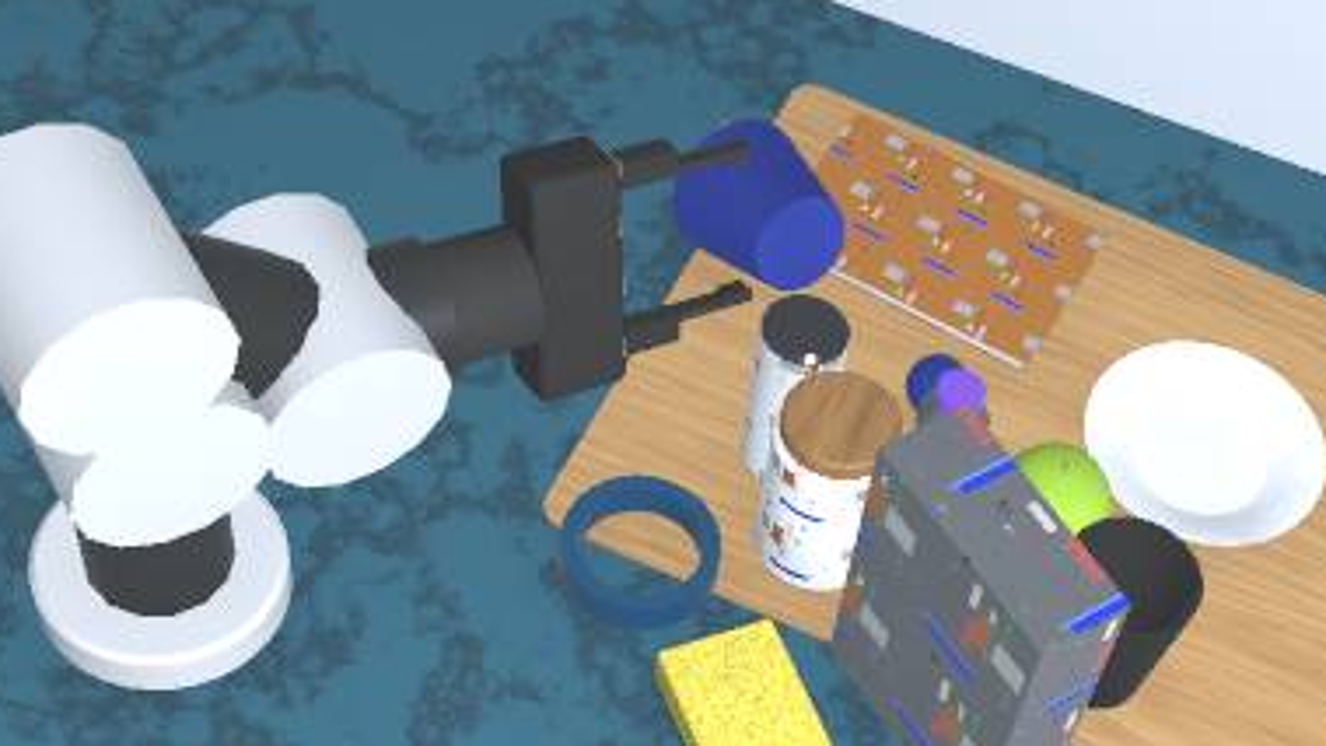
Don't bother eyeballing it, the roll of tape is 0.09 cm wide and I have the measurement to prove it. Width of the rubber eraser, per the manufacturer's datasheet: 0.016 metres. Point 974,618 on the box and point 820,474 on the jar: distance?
0.16 metres
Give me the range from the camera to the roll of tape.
1.44 metres
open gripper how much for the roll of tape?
0.09 cm can't be right. It looks like about 0.09 metres.
